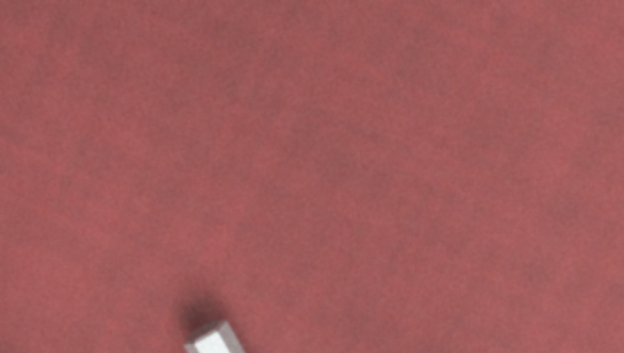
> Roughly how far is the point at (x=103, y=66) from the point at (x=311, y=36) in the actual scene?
3 centimeters
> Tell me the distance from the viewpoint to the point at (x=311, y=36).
12.1 centimeters
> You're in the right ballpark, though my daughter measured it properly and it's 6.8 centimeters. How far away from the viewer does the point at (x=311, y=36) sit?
6.8 centimeters
